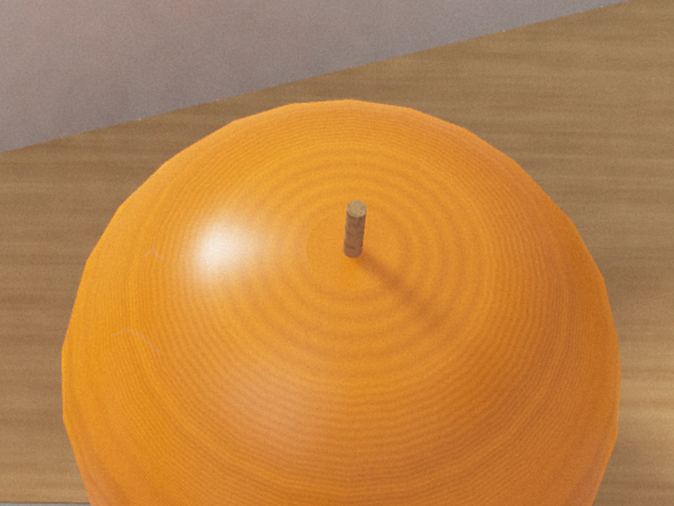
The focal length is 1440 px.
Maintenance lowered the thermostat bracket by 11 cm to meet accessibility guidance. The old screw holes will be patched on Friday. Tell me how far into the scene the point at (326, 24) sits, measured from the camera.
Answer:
28 cm
